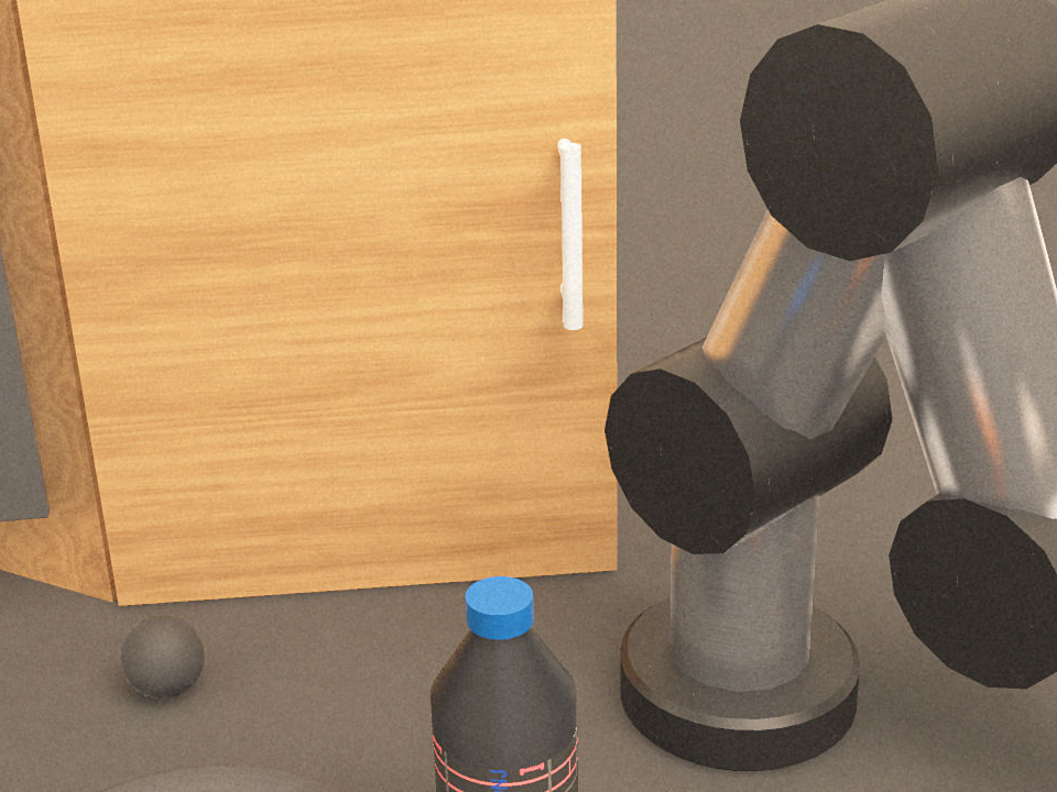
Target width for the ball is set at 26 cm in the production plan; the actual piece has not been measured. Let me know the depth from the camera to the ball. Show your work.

Physical size: about 4.7 cm
Edges: (120, 656), (204, 656)
Size in pixels = 204 - 120 = 84 px
Focal length: about 1700 px
Depth = focal length * physical size / size in pixels = 1700 * 4.7 / 84 = 95.1 cm
